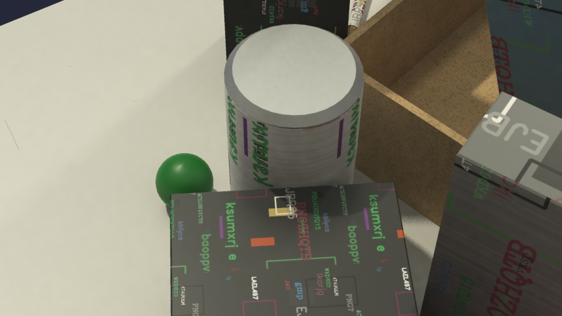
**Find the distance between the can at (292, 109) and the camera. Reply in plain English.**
The distance between the lens and the can at (292, 109) is 46.2 cm.

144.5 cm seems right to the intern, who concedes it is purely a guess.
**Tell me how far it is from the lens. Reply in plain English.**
In camera coordinates, the can at (292, 109) has a depth of 46.2 cm.

